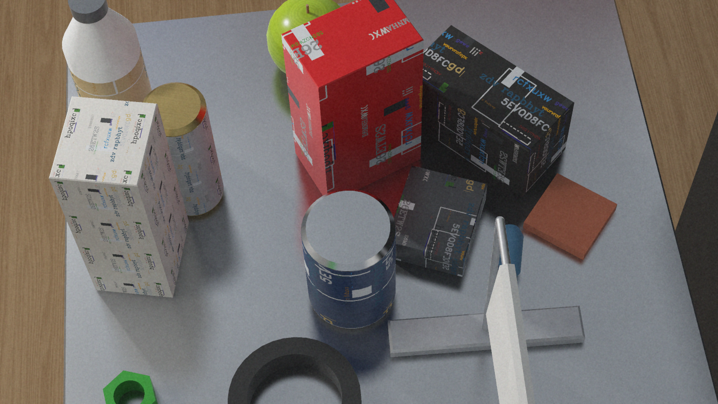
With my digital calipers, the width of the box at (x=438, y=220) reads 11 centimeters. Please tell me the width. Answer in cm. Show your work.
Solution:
Physical size = 11.0 cm (given)
No estimate is needed, so the answer is 11.0 cm.
